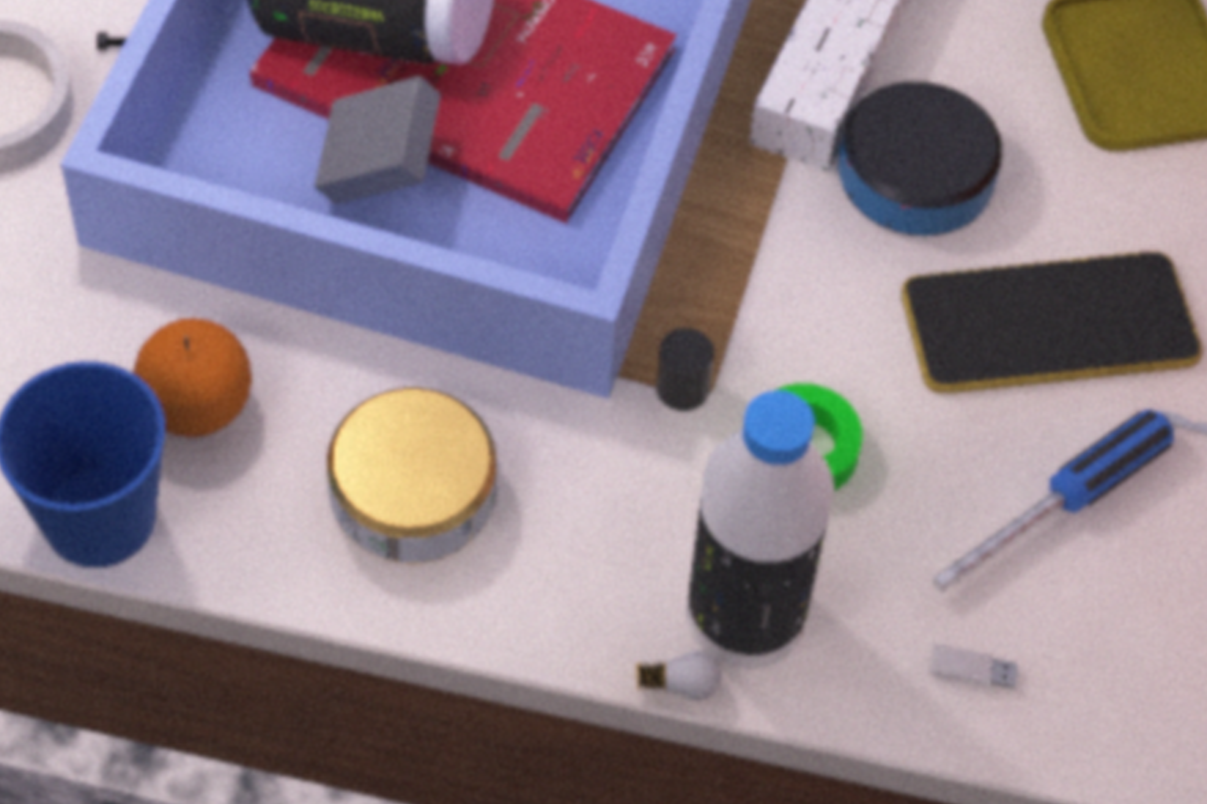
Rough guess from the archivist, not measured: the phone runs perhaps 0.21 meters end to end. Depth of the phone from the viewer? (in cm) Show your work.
Actual size ≈ 14.6 cm
Endpoints: (910, 336), (1186, 307)
Size in pixels = √((1186 - 910)² + (336 - 307)²) = 278 px
Focal length ≈ 2640 px
Distance = focal length · actual size / size in pixels = 2640 · 14.6 / 278 = 138.6 cm
